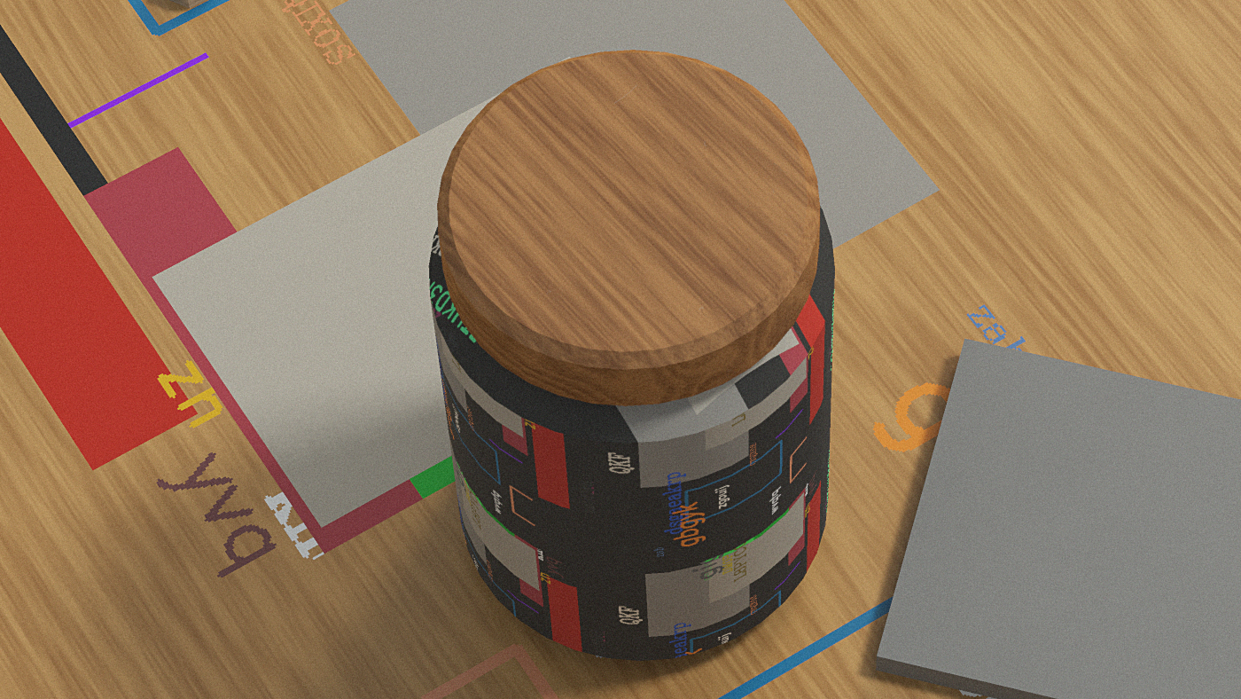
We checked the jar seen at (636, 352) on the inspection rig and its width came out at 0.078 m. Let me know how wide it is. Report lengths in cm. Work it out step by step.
Real size ≈ 7.8 cm, as given
There's nothing to calculate: the width is 7.8 cm.
